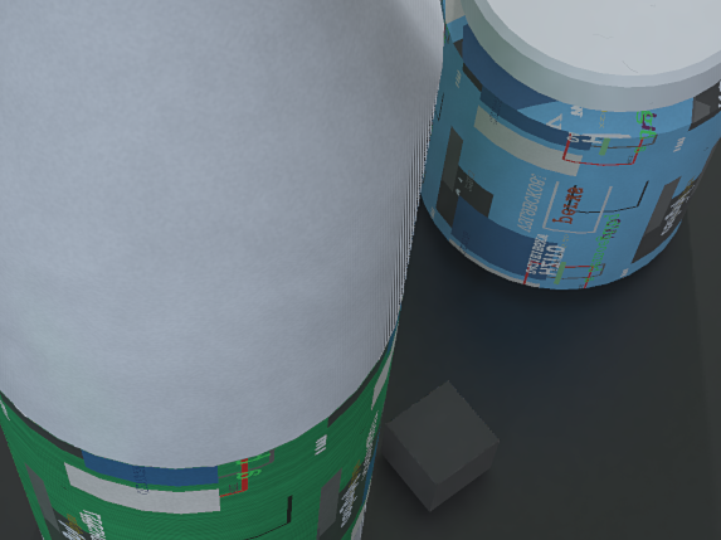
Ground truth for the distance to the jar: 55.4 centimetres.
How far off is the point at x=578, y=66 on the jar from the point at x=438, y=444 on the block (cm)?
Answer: 15.7 centimetres
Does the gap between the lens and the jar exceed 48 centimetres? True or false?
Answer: true
